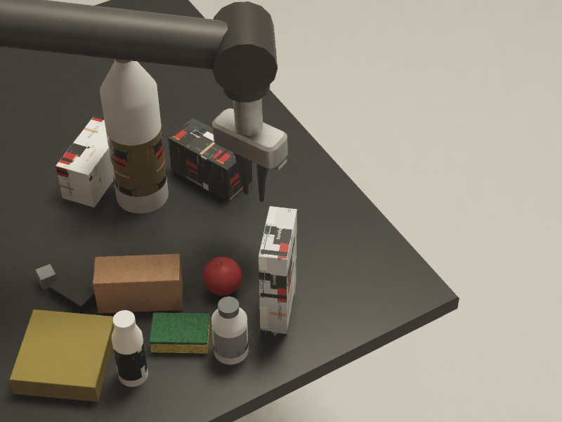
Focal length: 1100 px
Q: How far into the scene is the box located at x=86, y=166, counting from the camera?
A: 1.8m
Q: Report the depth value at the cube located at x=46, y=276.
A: 1.71m
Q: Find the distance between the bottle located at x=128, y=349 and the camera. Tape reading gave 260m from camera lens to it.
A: Roughly 1.53m. The 260m figure must have the wrong number or unit.
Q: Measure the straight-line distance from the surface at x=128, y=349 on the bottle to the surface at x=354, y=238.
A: 0.45m
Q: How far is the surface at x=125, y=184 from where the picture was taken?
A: 1.79m
